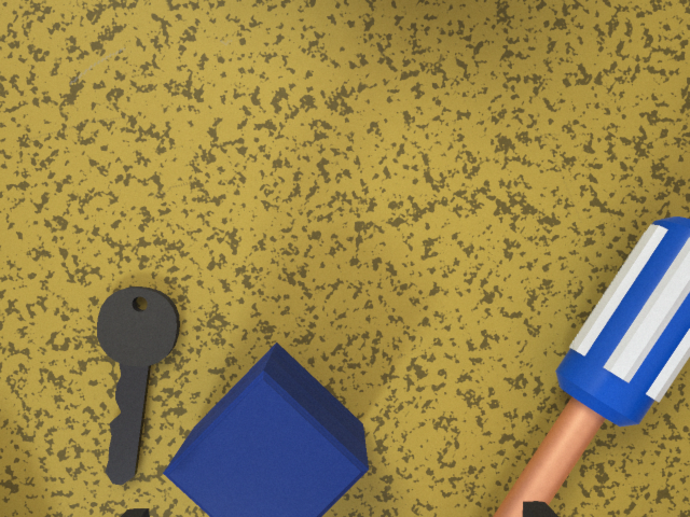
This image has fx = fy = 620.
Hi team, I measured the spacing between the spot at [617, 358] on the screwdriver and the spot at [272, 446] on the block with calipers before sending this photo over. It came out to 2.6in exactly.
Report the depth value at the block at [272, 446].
About 4.3in.
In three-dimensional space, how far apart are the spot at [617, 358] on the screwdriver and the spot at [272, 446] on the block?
2.6in.
